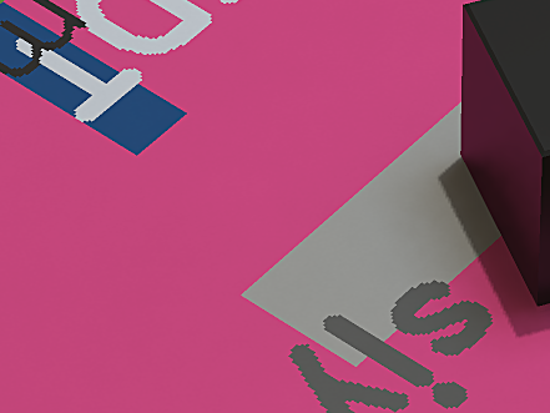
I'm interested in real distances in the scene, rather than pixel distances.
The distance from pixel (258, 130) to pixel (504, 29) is 5.8 centimeters.
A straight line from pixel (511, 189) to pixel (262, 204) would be 4.7 centimeters long.
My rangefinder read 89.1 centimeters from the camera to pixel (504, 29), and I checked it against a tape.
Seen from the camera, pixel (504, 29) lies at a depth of 89.1 centimeters.
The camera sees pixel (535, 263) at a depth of 89.2 centimeters.
